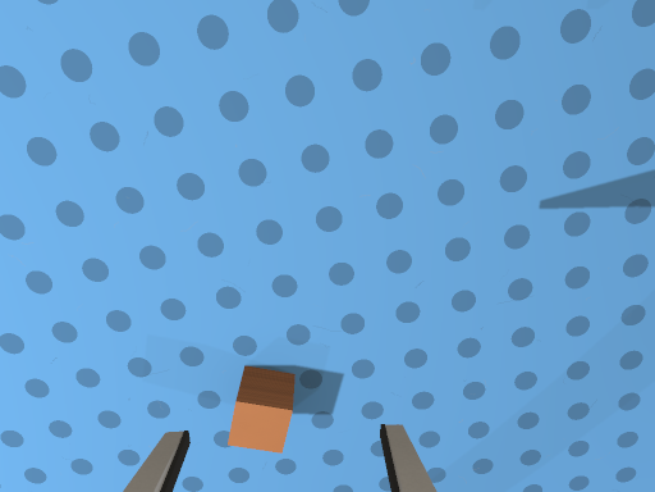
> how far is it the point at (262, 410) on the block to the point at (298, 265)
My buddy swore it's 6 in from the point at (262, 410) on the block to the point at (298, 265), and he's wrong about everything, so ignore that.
Looks like 4.1 in.
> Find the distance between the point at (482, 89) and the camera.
Roughly 10.3 in.
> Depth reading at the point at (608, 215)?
Estimated at 11.5 in.
